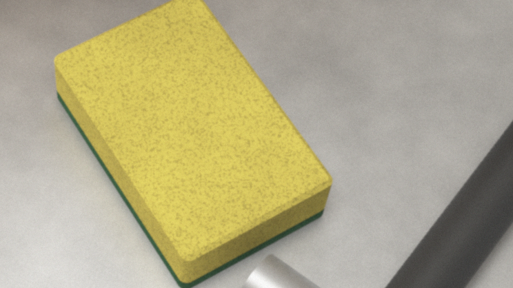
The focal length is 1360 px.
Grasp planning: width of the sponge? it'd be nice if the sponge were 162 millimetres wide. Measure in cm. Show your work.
Distance ≈ 56.0 cm
Edge pixels: (113, 184), (265, 86)
Size in pixels = √((265 - 113)² + (184 - 86)²) = 181 px
True size = distance · size in pixels / focal length = 56.0 · 181 / 1360 = 7.5 cm
